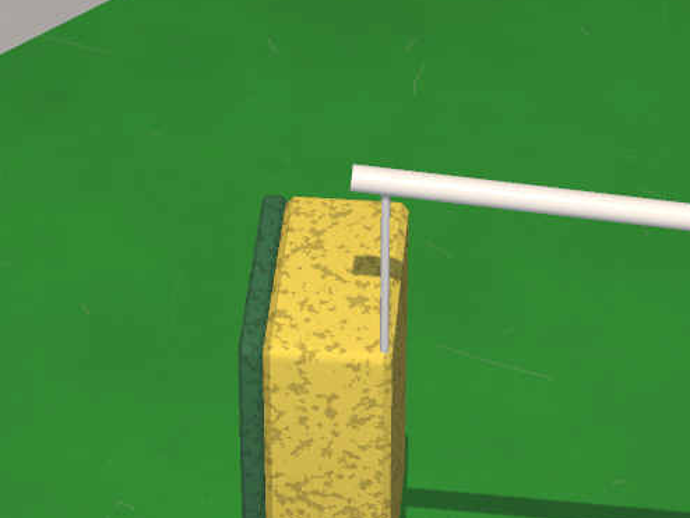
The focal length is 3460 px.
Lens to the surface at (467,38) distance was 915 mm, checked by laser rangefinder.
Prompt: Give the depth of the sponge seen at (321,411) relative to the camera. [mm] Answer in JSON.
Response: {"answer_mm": 628}

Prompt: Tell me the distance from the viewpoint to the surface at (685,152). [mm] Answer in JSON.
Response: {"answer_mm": 879}

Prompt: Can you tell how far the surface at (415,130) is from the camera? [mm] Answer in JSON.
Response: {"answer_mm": 885}

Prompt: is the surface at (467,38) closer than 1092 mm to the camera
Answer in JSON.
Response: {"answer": true}

